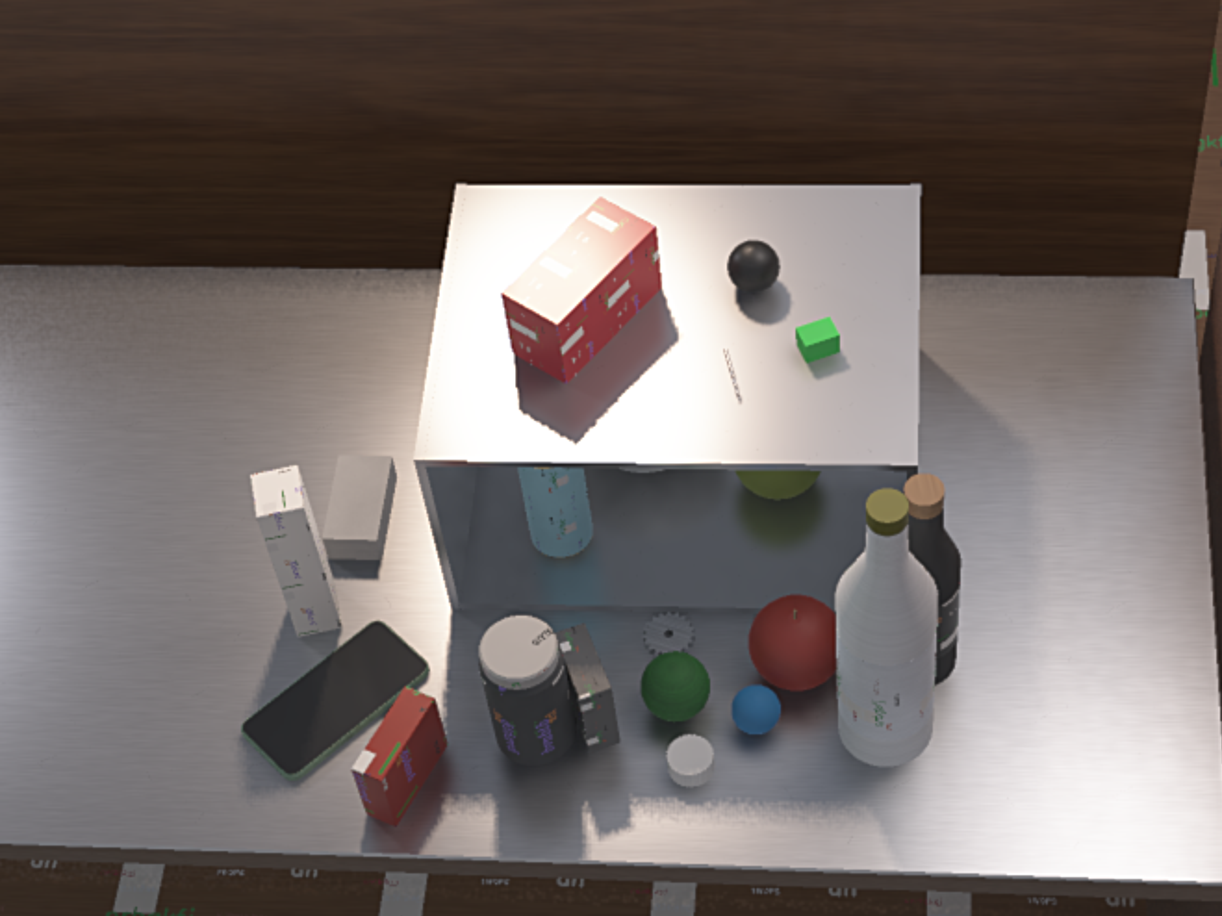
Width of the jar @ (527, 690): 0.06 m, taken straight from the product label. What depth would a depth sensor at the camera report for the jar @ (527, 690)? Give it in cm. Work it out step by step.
True span ≈ 6.0 cm (given)
Edges: (487, 698), (567, 682)
Span in the image = √((567 - 487)² + (698 - 682)²) = 82 px
Focal length ≈ 2460 px
Depth = focal length · true span / span in the image = 2460 · 6.0 / 82 = 180.0 cm
